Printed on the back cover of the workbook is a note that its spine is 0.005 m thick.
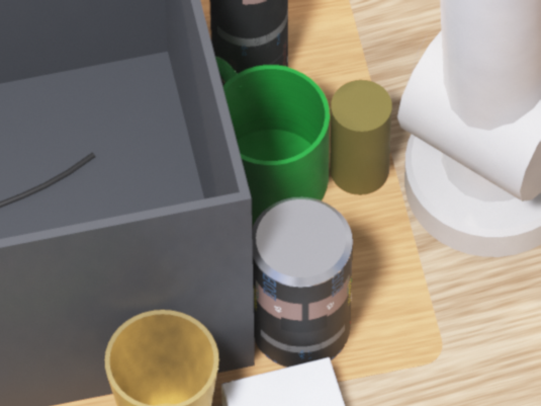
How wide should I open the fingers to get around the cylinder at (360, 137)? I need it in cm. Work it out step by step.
Distance ≈ 263.2 cm
Opposite edges: (331, 137), (389, 137)
Apparent size = 389 − 331 = 58 px
Focal length ≈ 3930 px
Real size = distance × apparent size ÷ focal length = 263.2 × 58 ÷ 3930 = 3.9 cm
